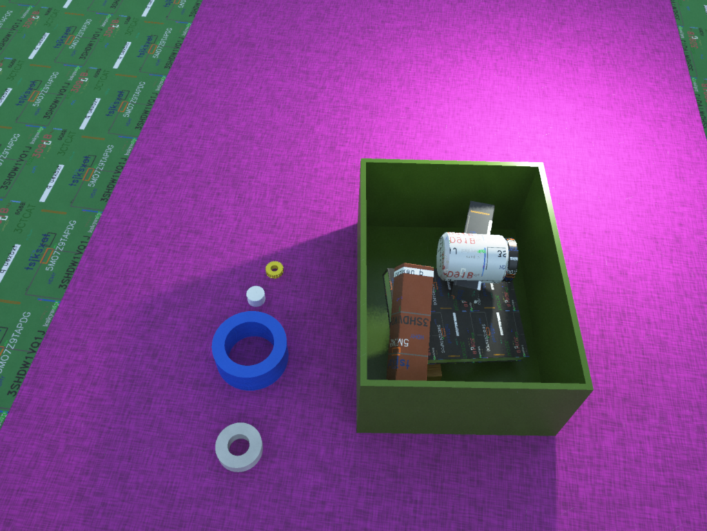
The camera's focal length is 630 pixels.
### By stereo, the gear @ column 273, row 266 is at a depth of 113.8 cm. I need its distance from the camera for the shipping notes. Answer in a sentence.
Along the camera's viewing axis, the gear @ column 273, row 266 is 113.8 cm out.

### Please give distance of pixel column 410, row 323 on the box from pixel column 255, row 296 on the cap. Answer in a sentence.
Measured in 3D, the distance from pixel column 410, row 323 on the box to pixel column 255, row 296 on the cap is 30.9 cm.

